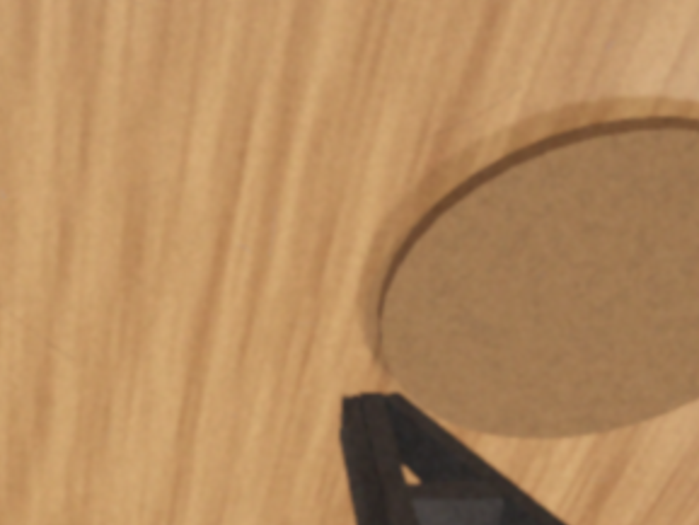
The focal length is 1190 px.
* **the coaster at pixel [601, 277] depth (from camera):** 24.8cm
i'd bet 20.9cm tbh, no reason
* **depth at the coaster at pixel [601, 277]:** 24.8cm
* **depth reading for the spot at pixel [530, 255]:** 24.1cm
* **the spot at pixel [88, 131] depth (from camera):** 20.6cm
